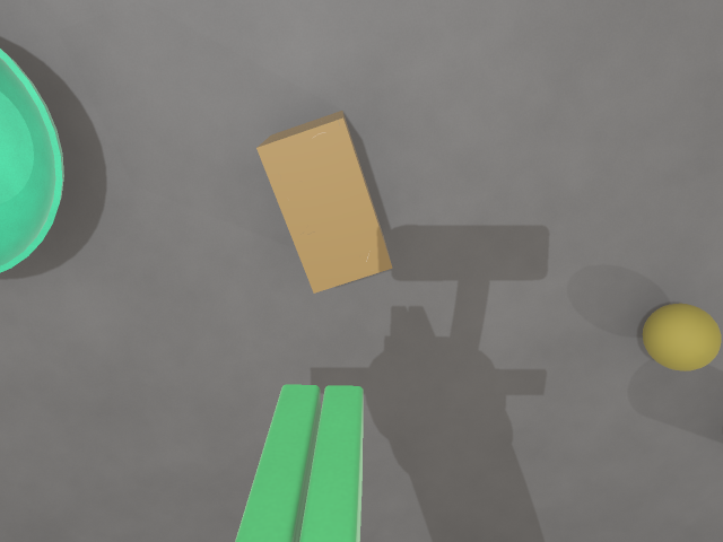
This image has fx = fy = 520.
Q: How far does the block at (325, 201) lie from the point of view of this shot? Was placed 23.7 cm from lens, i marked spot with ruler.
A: 23.7 cm
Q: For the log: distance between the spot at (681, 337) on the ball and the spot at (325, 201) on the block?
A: 21.5 cm
